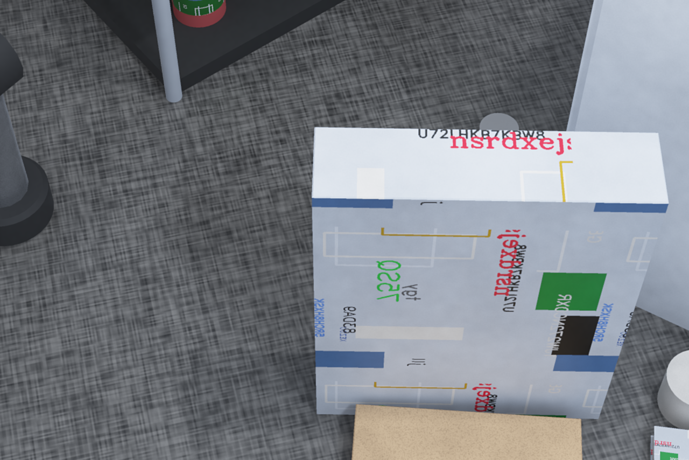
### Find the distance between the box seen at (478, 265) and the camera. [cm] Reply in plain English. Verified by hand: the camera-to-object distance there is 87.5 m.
About 87.5 centimeters, going by the photo. Is 87.5 m a typo?

